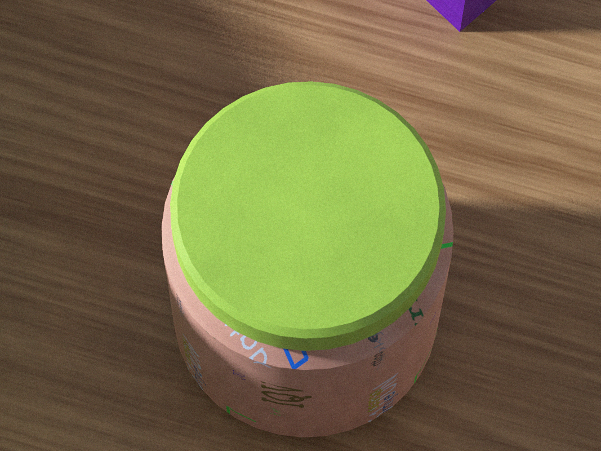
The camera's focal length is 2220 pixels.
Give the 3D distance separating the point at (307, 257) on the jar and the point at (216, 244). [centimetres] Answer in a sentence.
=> Between the point at (307, 257) on the jar and the point at (216, 244), the distance is 2.5 cm.
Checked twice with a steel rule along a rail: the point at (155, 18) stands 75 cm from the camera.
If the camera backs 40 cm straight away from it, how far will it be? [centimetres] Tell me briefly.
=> That would be 115 cm.
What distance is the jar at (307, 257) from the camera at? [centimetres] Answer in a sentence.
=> Relative to the camera, the jar at (307, 257) sits at a depth of 61.6 cm.
